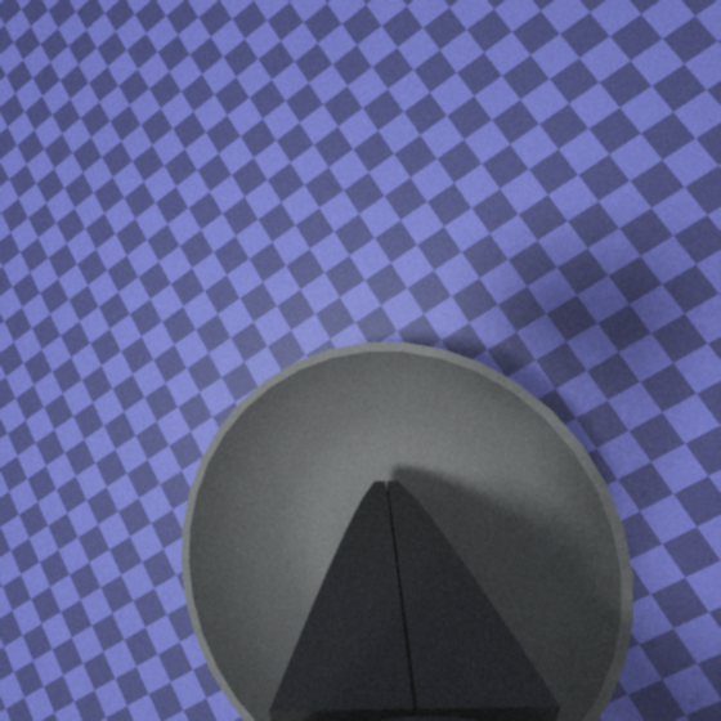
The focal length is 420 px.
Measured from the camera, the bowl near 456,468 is 16 centimeters away.
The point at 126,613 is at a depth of 19 centimeters.
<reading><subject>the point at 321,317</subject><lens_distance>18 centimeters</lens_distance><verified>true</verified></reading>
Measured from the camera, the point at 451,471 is 16 centimeters away.
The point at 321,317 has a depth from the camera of 18 centimeters.
